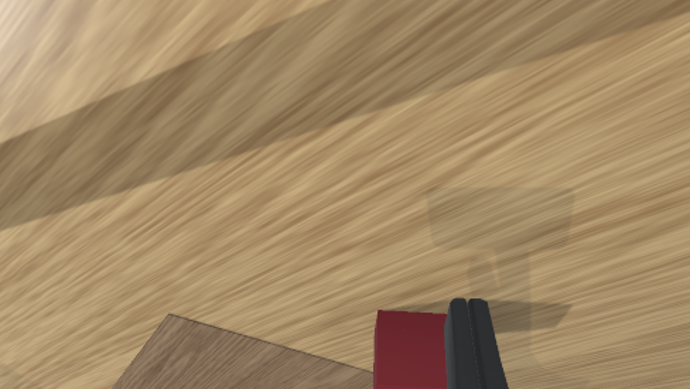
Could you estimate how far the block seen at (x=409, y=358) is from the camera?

approx. 299 mm

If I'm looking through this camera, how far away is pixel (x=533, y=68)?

approx. 178 mm

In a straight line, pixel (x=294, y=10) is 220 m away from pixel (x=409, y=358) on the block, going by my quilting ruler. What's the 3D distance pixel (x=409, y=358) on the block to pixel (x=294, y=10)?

It looks closer to 219 mm, so I'd double-check that 220 m.

